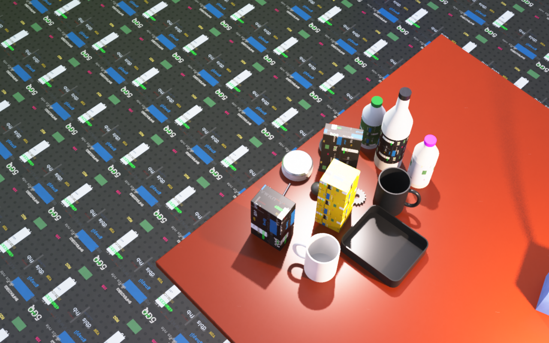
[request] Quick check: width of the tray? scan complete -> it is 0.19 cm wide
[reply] 0.19 cm can't be right. It looks like about 0.19 m.
